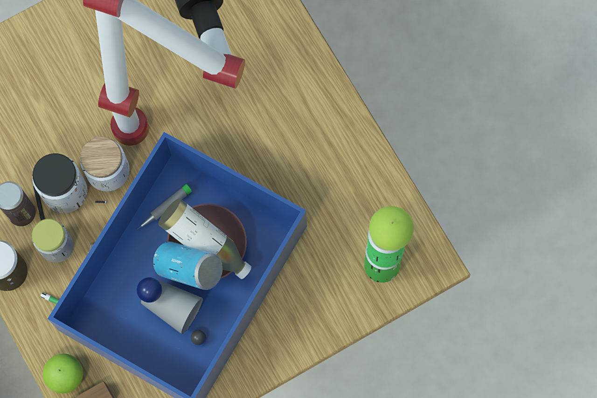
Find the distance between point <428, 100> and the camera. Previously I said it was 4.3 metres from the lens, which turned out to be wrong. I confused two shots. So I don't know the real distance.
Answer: 3.71 metres
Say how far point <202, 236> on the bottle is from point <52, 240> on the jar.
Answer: 0.28 metres
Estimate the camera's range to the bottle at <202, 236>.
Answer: 2.83 metres
